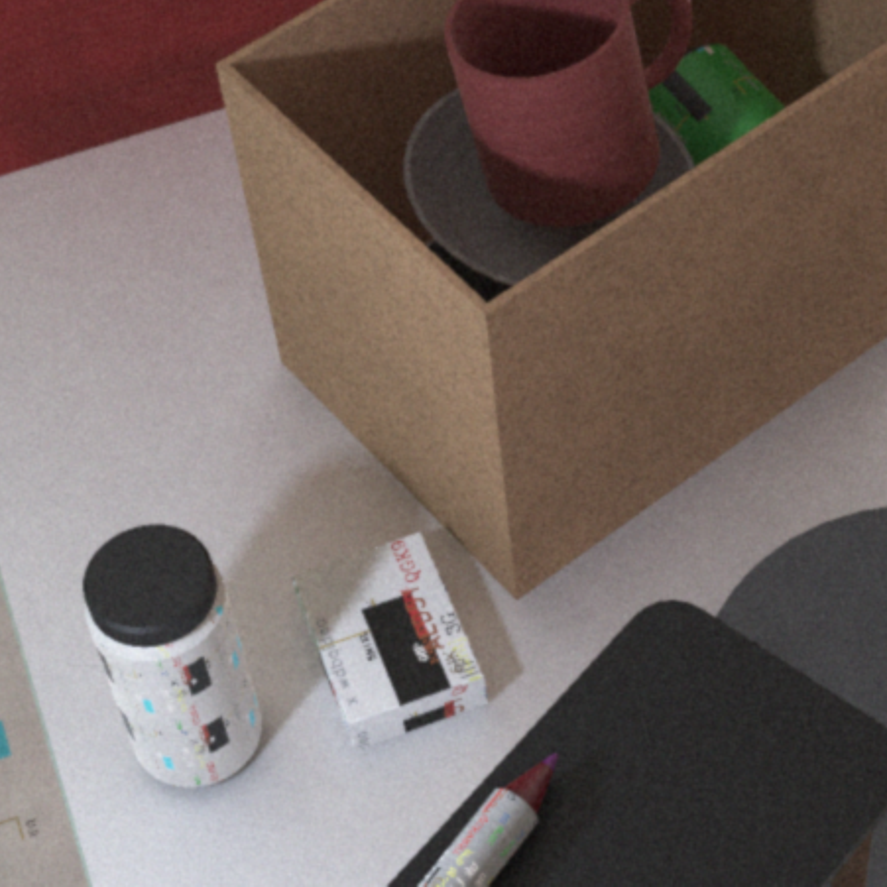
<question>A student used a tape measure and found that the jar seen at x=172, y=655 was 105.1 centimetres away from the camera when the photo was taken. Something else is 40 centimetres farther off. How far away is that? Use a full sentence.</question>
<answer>It works out to 145.1 centimetres.</answer>
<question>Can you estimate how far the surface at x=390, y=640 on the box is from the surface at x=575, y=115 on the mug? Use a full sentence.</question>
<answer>The distance from the surface at x=575, y=115 on the mug to the surface at x=390, y=640 on the box is 26.3 centimetres.</answer>
